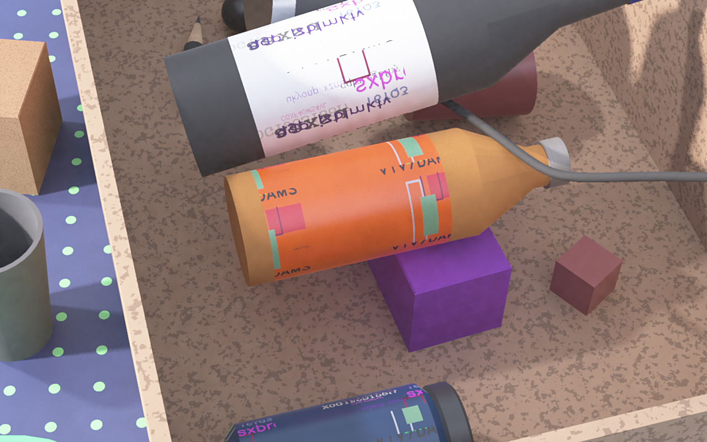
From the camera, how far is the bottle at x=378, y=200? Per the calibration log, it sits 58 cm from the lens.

58 cm

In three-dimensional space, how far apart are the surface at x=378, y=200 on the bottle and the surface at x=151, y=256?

15.8 cm

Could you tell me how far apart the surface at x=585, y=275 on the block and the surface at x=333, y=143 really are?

17.4 cm

